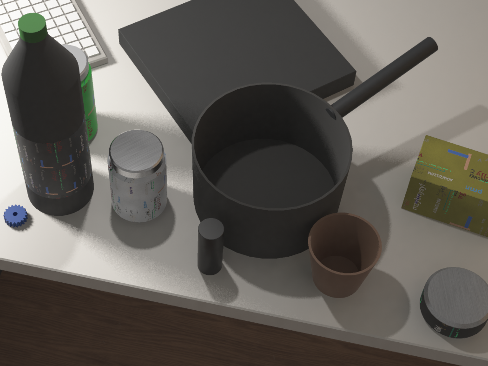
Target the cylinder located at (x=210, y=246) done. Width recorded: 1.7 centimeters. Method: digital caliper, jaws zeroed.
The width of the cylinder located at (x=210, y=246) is 1.7 centimeters.
